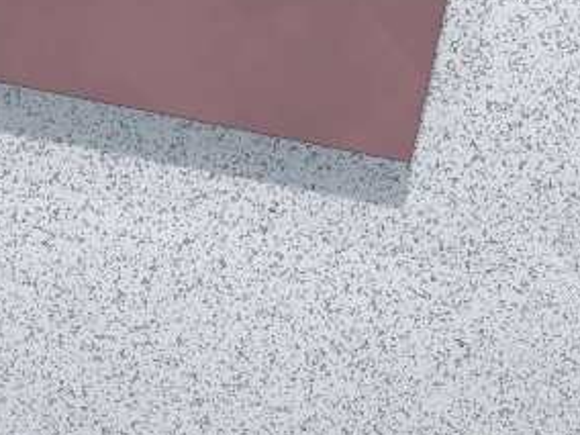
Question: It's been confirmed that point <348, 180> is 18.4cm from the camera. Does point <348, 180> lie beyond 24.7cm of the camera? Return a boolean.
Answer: false

